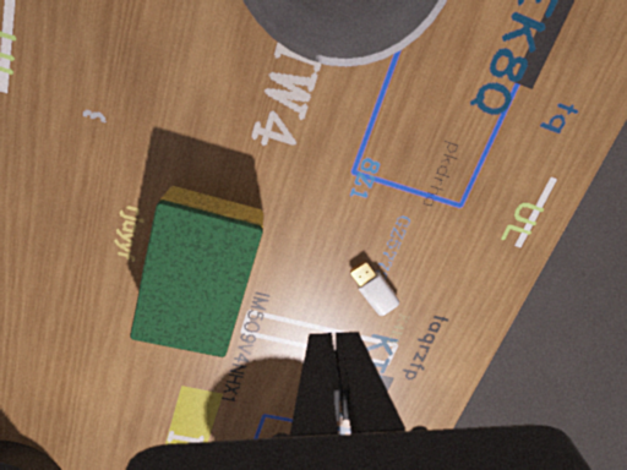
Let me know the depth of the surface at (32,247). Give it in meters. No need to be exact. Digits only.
0.25
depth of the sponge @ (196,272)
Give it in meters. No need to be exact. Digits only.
0.23
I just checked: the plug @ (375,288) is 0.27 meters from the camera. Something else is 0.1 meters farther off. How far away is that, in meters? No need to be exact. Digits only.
0.37
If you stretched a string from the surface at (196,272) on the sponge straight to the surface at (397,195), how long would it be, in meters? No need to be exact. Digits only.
0.12
